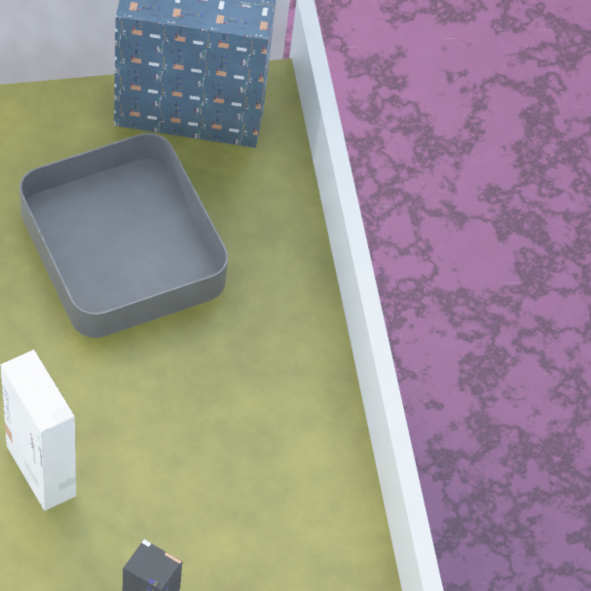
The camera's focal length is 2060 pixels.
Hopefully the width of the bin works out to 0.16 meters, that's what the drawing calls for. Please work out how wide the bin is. 0.21 meters
